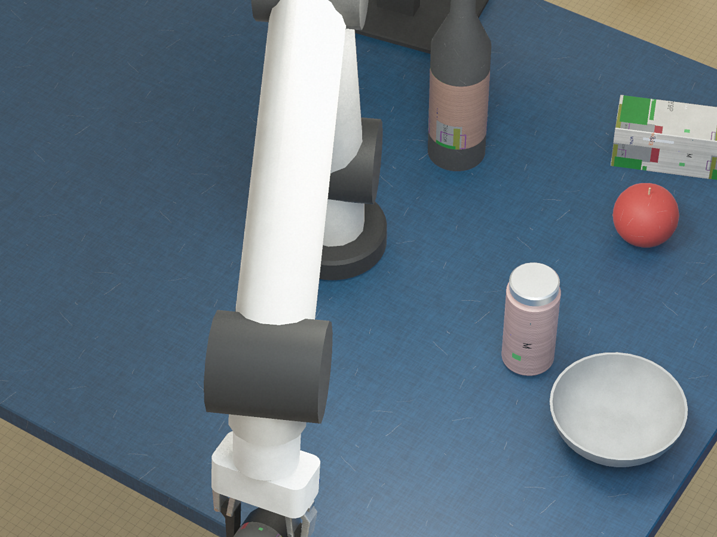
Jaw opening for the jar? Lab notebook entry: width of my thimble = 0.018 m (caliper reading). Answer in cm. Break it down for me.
Distance from the camera: about 239.4 cm
Opposite edges: (504, 316), (557, 321)
Span in the image = sqrt((557 - 504)^2 + (321 - 316)^2) = 53 px
Focal length: about 2060 px
Physical span = distance from the camera * span in the image / focal length = 239.4 * 53 / 2060 = 6.2 cm
